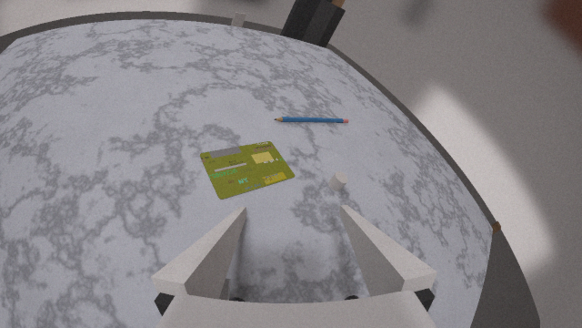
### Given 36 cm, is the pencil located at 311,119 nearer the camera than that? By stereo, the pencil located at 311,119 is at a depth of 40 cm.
No

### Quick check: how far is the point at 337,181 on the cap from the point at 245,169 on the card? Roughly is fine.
13 cm

